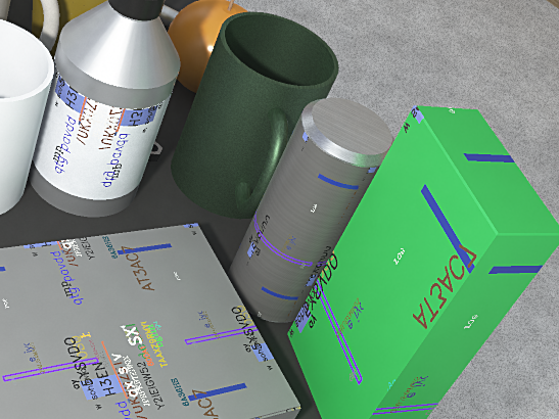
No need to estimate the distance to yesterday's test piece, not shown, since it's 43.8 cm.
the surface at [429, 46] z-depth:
234.8 cm.
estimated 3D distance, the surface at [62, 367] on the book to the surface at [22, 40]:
19.3 cm.
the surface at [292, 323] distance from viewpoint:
58.3 cm.
